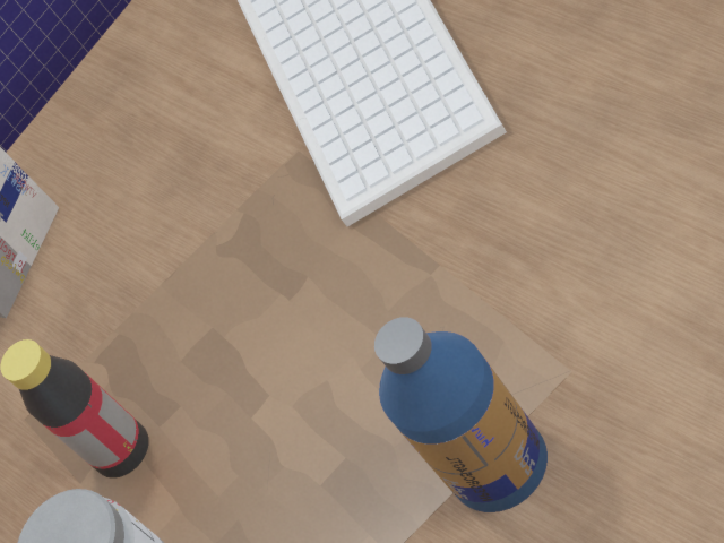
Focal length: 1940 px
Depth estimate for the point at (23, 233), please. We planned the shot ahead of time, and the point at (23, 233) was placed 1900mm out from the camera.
1900mm.
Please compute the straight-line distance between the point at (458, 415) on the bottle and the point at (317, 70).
Approximately 530mm.
